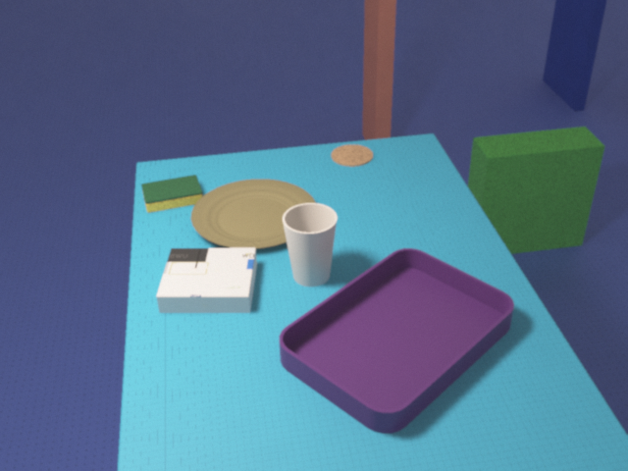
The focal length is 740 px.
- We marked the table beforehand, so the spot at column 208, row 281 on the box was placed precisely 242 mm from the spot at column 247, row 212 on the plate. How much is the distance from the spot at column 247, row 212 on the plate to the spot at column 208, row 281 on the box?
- 242 mm
